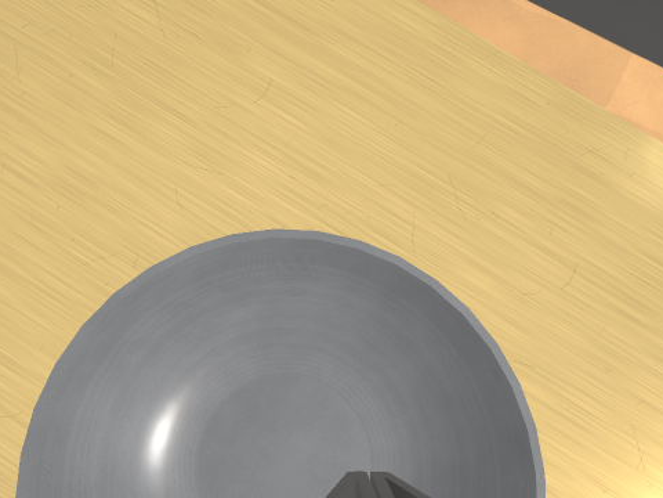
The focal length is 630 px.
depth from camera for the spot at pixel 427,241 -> About 278 mm.
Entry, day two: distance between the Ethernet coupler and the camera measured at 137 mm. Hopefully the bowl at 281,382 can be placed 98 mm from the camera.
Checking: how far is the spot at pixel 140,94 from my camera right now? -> About 280 mm.
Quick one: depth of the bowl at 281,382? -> About 258 mm.
